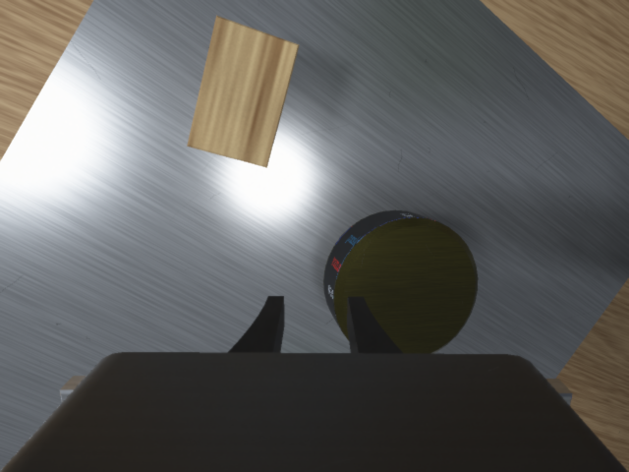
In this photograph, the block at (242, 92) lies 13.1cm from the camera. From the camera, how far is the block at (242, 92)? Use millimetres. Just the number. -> 131
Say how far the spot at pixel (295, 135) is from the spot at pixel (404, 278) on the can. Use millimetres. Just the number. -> 74
